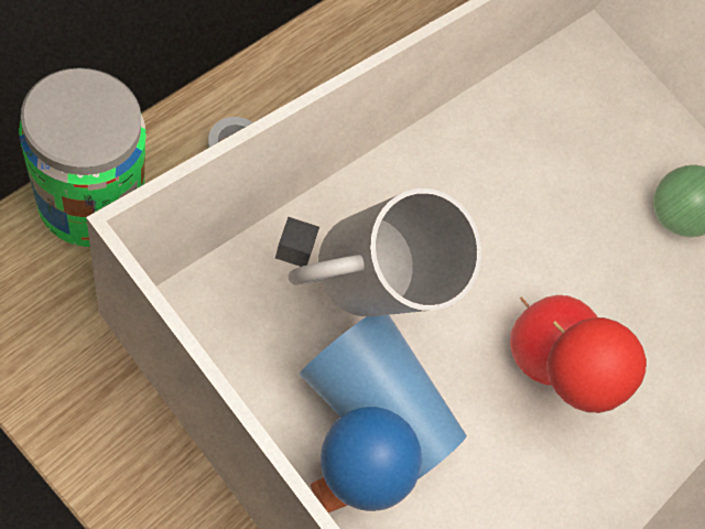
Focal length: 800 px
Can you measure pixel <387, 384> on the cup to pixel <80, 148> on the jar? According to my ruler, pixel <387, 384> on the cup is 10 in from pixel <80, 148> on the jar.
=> Straight line: 10 in.
